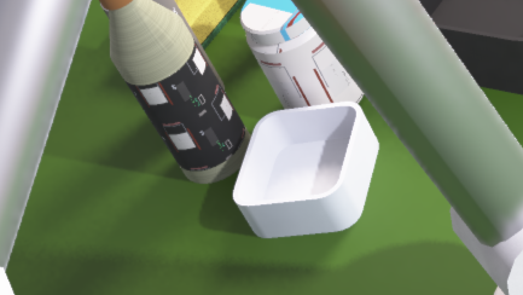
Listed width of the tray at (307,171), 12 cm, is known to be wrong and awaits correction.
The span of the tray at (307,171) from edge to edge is 10 cm.
